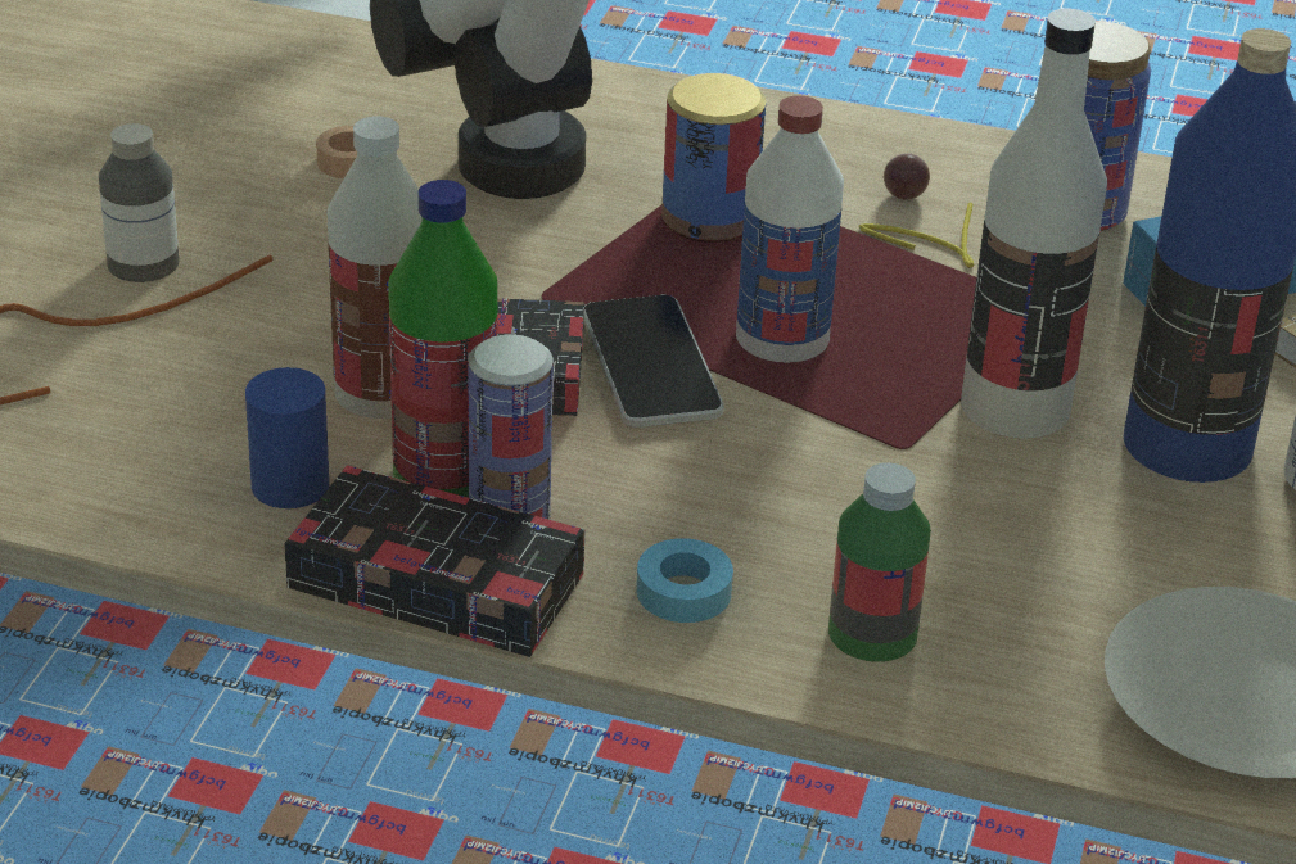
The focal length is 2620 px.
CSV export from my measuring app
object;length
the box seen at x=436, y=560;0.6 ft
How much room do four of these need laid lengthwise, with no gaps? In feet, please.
That comes to 2.4 ft.
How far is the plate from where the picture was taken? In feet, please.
Depth: 5.5 ft.
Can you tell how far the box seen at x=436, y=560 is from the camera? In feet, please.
Depth: 5.6 ft.
